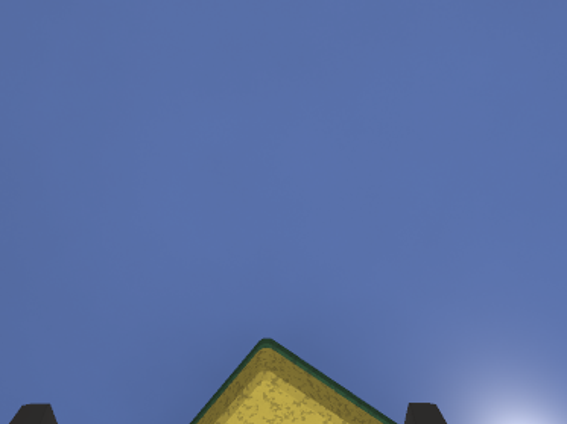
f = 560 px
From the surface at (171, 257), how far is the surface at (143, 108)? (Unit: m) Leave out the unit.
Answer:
0.047
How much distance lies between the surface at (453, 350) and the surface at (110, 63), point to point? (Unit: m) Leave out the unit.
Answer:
0.142
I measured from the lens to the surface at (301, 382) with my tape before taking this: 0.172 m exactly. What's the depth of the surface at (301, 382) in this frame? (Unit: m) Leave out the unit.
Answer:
0.172
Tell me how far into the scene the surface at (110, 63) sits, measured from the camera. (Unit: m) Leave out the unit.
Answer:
0.163
